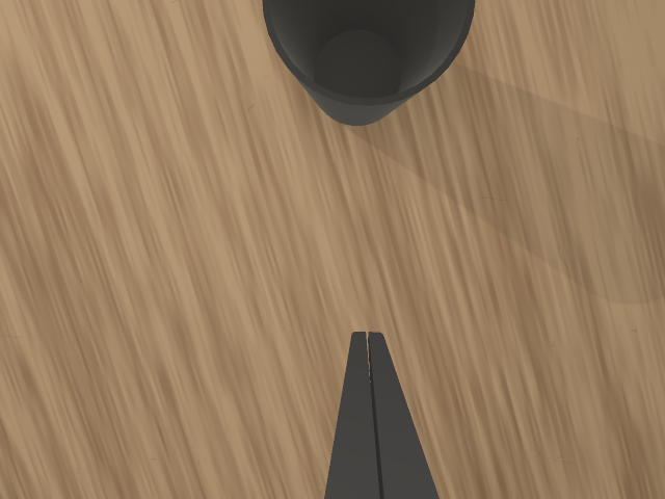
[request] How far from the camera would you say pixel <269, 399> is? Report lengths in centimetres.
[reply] 26.1 cm
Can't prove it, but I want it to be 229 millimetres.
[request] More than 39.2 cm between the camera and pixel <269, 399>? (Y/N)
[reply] N
